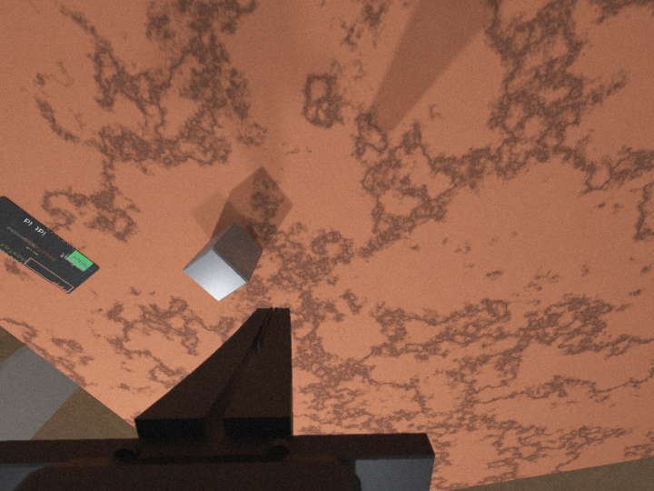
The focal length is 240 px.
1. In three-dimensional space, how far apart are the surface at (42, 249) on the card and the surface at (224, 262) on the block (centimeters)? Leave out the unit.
19.2
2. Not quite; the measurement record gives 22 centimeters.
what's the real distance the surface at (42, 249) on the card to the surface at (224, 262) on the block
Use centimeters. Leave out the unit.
22
